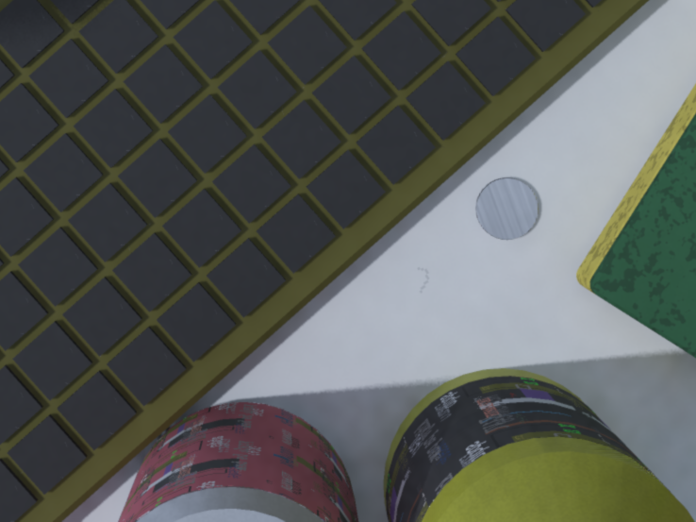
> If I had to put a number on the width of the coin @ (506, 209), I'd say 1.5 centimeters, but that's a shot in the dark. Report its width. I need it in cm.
That'd be about 1.8 cm.
